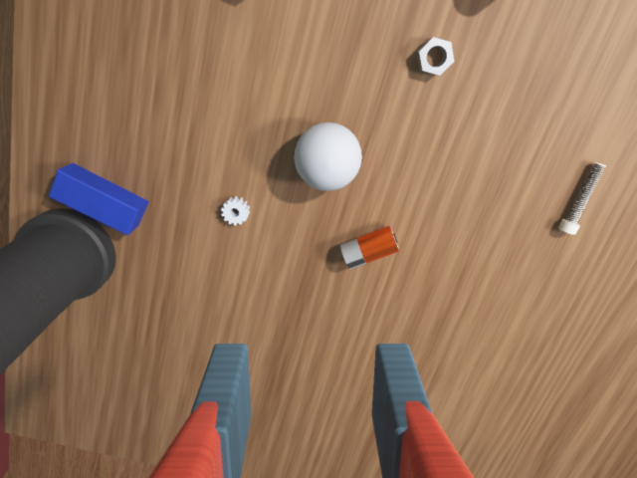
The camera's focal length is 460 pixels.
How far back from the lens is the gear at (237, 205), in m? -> It's roughly 0.428 m from the lens.
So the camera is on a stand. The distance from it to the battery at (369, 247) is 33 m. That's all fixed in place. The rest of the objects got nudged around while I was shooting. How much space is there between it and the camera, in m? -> Roughly 0.425 m. The 33 m figure must have the wrong number or unit.
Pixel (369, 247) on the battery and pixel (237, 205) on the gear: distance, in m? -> 0.128 m or so.
